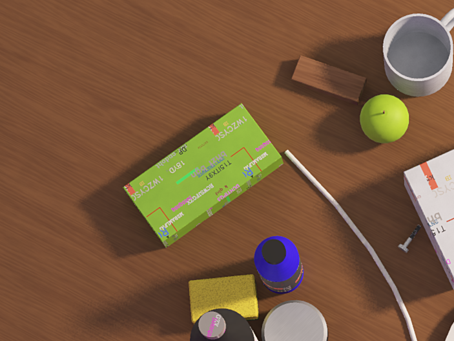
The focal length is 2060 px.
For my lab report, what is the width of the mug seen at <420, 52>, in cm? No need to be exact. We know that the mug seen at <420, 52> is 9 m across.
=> Roughly 9 centimeters. The 9 m figure must have the wrong number or unit.
